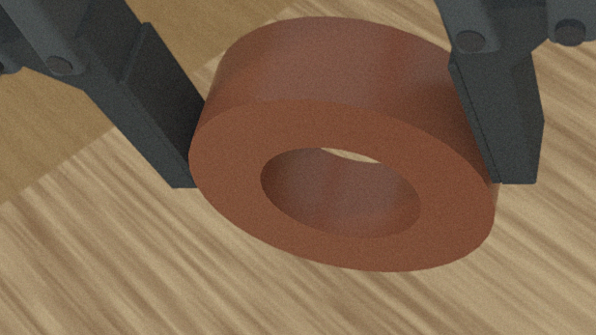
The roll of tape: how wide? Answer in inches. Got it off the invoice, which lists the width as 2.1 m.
About 2.1 inches, going by the photo. Is 2.1 m a typo?

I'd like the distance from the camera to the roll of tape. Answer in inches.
Around 7.2 inches.

